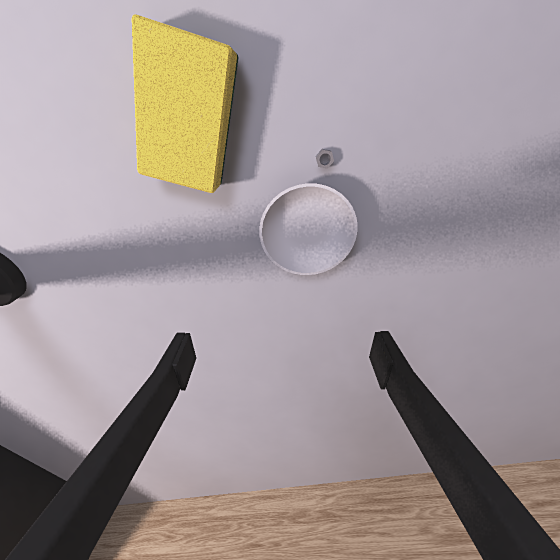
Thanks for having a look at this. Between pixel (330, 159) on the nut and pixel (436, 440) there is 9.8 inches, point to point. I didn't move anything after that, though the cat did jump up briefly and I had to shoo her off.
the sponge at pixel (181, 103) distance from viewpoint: 8.6 inches.
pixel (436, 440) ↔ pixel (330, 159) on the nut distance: 9.8 inches.
